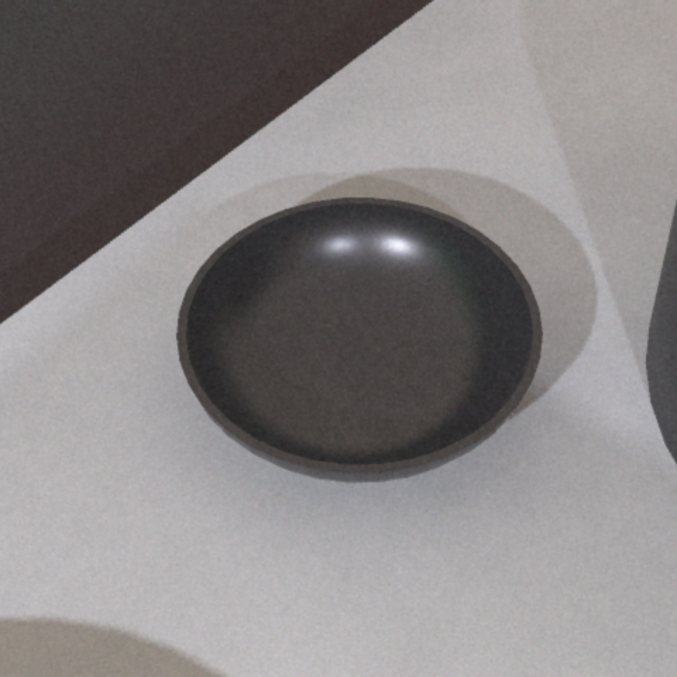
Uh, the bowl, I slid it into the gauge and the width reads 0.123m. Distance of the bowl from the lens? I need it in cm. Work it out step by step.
Actual size = 12.3 cm, as given
Opposite edges: (177, 339), (542, 339)
Apparent size = 542 - 177 = 365 px
Focal length ~ 1300 px
Distance from the camera = focal length * actual size / apparent size = 1300 * 12.3 / 365 = 43.8 cm
